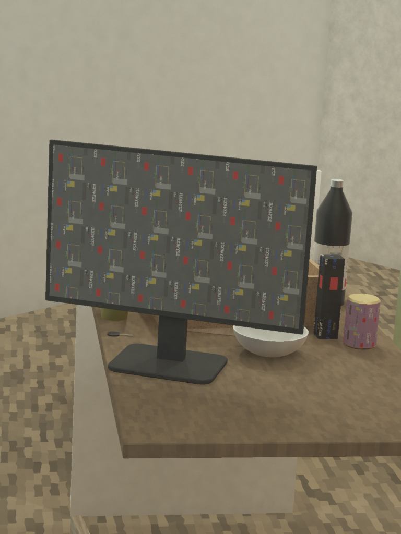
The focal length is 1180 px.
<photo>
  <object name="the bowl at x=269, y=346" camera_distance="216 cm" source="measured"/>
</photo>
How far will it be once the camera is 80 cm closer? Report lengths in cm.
136 cm
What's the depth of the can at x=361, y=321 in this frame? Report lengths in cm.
226 cm
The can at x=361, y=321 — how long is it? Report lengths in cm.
11 cm
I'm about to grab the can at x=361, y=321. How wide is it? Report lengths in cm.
6 cm
